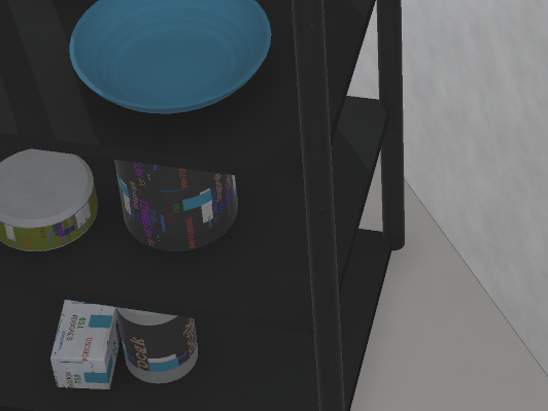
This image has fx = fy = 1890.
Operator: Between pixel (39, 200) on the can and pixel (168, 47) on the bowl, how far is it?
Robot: Somewhere around 6.7 inches.
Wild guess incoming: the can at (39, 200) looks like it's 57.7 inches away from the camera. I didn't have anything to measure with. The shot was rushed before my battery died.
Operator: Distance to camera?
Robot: 56.6 inches.
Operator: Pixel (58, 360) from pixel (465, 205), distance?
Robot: ~42.5 inches
